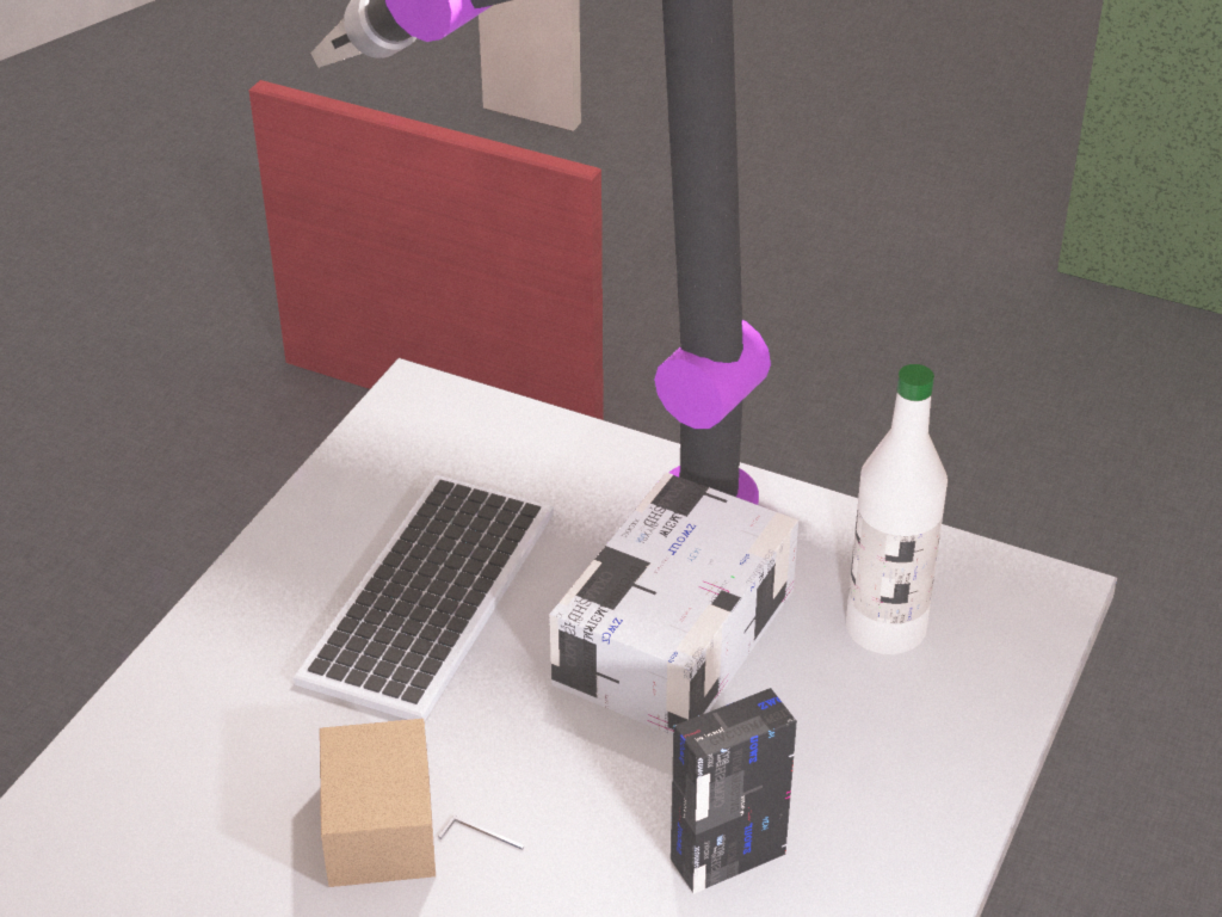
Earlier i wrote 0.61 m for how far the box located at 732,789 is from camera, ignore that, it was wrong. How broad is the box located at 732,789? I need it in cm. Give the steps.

Depth ≈ 165.4 cm
Opposite edges: (671, 789), (790, 792)
Size in pixels = √((790 − 671)² + (792 − 789)²) = 119 px
Focal length ≈ 2040 px
True size = depth × size in pixels / focal length = 165.4 × 119 / 2040 = 9.6 cm
